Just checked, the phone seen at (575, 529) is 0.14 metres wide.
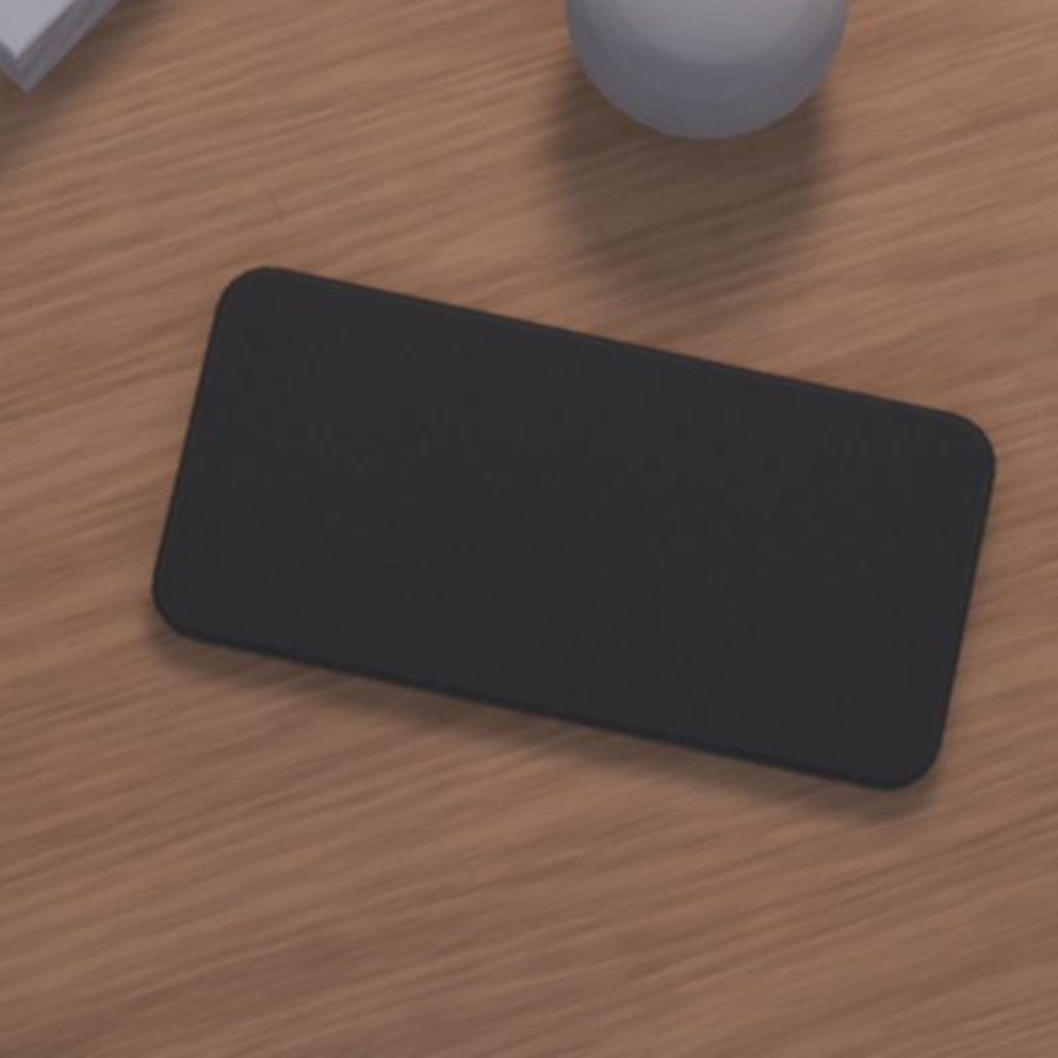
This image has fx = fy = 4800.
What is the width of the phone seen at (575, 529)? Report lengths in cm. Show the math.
Actual span = 14.0 cm (your figure)
So the width is 14.0 cm.
